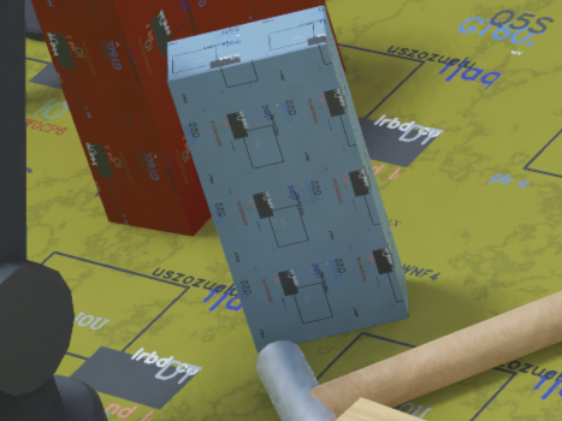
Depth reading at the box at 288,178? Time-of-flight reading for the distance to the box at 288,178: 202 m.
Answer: That 202 m doesn't fit this picture. I'd estimate 202cm.
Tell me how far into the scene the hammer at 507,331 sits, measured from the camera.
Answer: about 200cm
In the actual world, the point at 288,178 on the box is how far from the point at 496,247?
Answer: about 15cm
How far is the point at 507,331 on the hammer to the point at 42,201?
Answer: about 38cm
